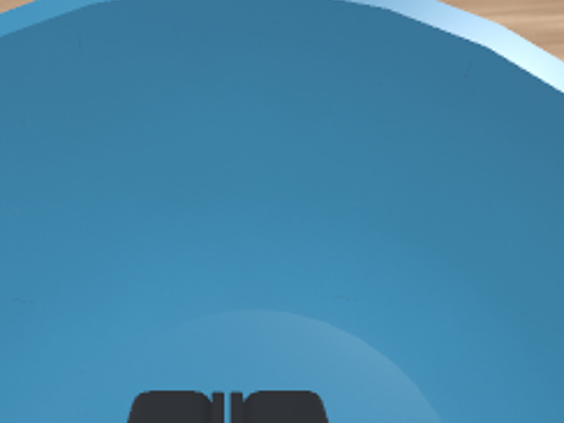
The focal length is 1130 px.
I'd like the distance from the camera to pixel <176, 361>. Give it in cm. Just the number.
17.8
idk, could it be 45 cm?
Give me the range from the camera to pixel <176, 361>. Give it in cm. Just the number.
17.8
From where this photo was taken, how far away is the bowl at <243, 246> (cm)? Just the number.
17.5
